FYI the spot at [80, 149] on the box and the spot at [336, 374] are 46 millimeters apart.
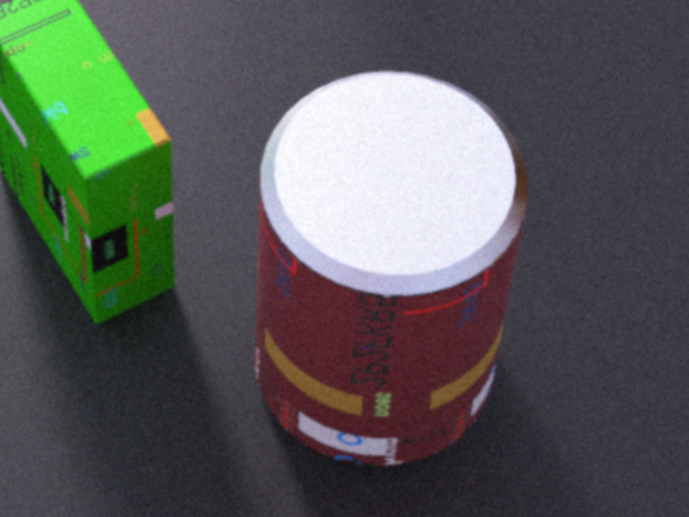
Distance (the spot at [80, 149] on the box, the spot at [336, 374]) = 46 millimeters
